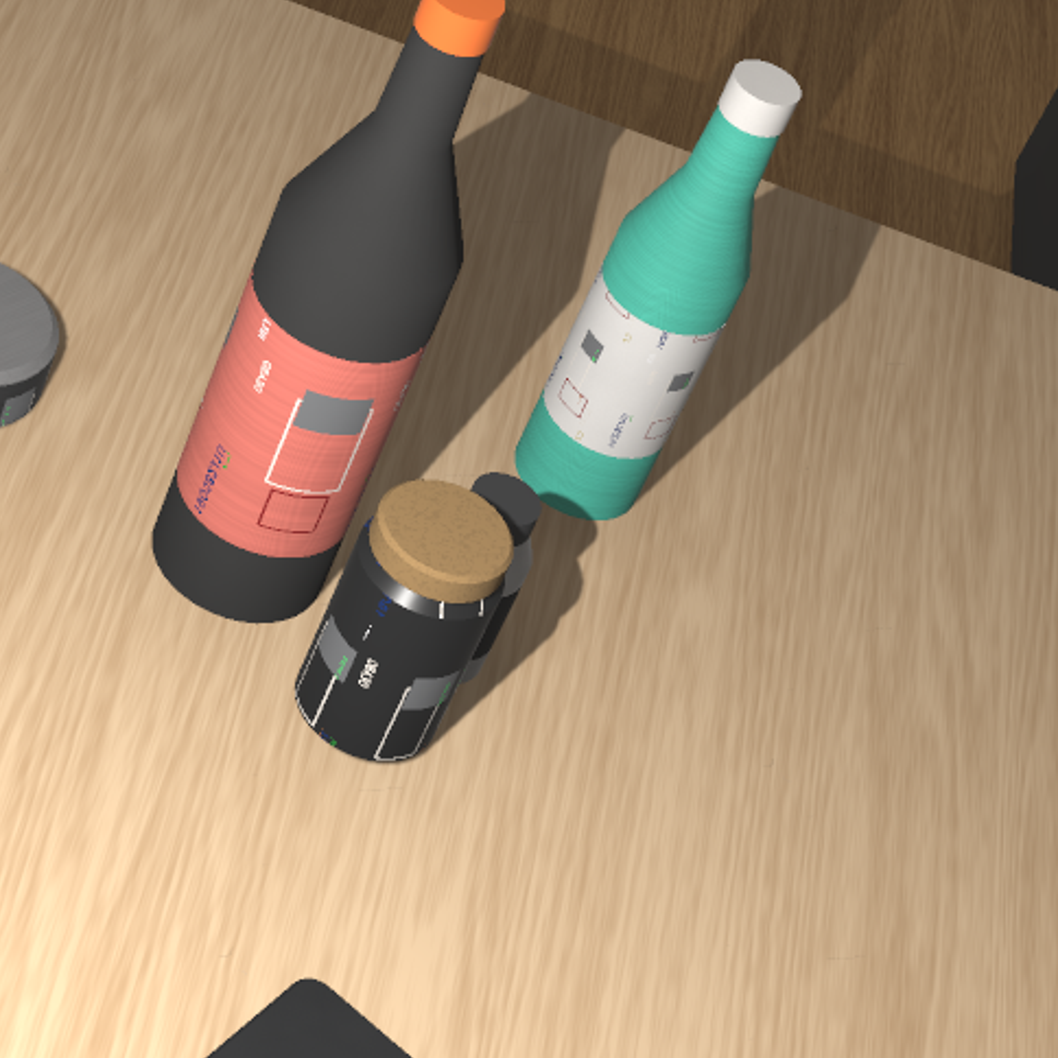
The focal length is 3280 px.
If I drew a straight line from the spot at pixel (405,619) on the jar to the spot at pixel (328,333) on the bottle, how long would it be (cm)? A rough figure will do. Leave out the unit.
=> 11
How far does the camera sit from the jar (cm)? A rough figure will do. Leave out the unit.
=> 127
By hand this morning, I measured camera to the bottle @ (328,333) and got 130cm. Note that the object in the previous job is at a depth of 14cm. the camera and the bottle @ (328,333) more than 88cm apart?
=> Yep.
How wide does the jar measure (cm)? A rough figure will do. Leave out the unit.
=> 6
